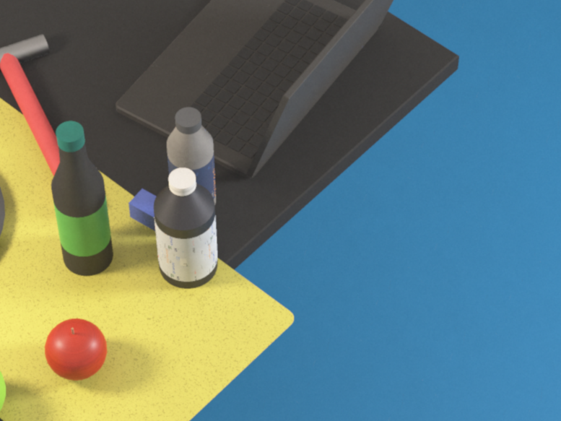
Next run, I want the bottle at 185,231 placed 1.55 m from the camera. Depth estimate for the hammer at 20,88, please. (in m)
2.24 m.
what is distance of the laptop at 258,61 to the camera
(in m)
2.29 m.
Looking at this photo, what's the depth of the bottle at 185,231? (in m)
2 m.
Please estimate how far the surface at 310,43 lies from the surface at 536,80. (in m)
0.99 m.
